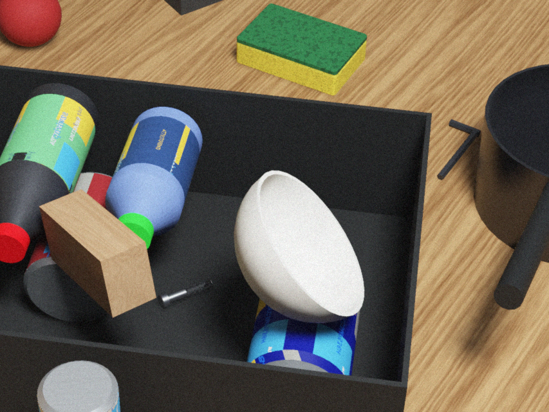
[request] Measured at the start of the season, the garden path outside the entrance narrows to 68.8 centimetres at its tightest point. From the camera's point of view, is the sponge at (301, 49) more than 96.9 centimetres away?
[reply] Yep
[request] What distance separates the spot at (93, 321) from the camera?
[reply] 109.2 centimetres
